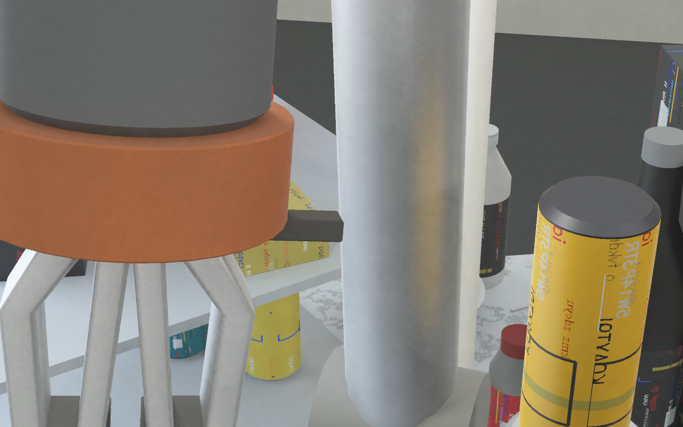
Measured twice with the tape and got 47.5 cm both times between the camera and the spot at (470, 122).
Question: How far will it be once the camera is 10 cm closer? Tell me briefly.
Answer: That comes to 37.5 cm.

